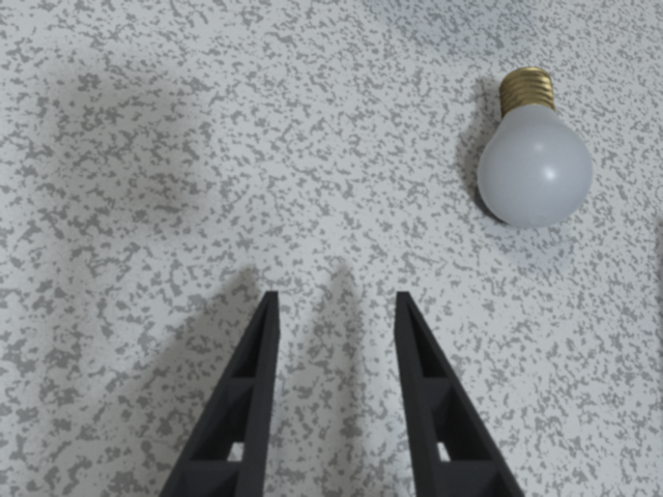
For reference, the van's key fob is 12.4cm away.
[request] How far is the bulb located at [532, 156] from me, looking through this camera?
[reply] 15.8cm.
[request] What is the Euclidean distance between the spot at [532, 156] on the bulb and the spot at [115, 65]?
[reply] 11.8cm.
